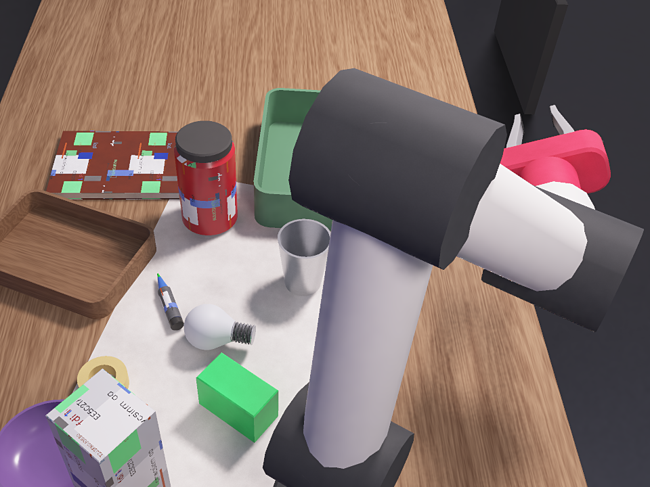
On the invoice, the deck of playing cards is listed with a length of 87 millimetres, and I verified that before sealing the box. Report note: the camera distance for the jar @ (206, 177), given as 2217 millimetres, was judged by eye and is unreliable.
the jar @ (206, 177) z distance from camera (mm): 1008
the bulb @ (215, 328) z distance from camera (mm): 925
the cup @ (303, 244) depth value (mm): 1030
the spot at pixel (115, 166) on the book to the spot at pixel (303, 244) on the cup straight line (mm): 340
